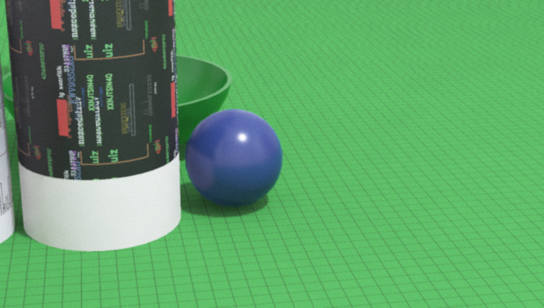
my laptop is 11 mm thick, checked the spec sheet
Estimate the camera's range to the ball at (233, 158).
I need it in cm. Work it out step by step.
True span ≈ 5.5 cm
Edges: (199, 123), (268, 192)
Apparent span = √((268 - 199)² + (192 - 123)²) = 98 px
Focal length ≈ 1020 px
Depth = focal length × true span / apparent span = 1020 × 5.5 / 98 = 57.2 cm
